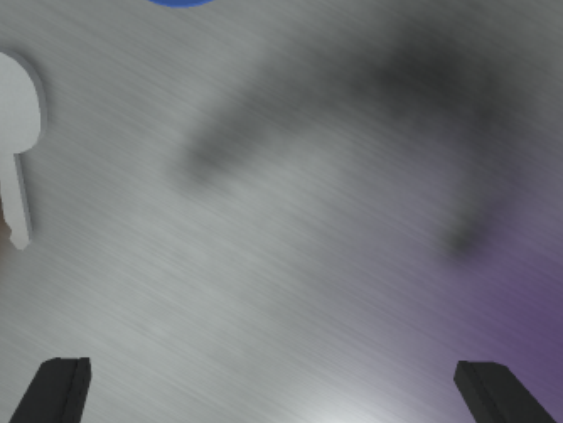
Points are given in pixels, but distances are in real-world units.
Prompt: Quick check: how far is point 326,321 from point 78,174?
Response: 2.9 inches.

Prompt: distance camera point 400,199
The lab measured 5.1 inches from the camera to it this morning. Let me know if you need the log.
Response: 5.1 inches.

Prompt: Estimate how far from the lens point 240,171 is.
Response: 5.2 inches.

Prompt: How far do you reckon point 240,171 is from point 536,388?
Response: 3.5 inches.

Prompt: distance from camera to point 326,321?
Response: 5.9 inches.

